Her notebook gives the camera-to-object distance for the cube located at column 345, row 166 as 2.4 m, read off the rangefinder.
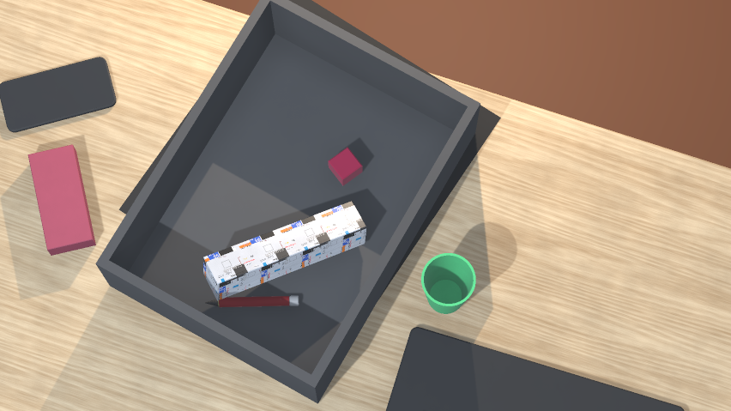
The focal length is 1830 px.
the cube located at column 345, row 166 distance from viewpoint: 2.4 m
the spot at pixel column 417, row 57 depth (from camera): 3.2 m
